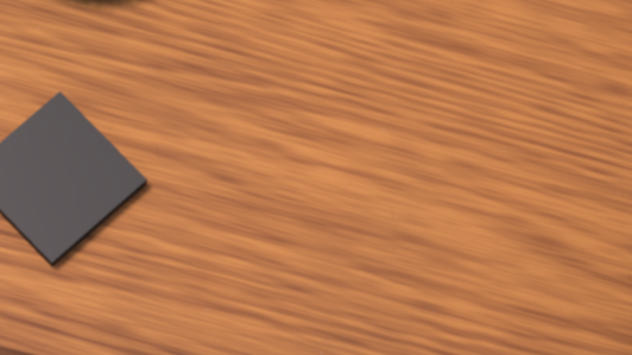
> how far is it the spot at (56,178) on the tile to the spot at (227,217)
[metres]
0.07 metres
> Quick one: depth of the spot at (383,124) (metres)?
1.36 metres
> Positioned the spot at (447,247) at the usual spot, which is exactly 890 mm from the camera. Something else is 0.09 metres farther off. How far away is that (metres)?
0.98 metres
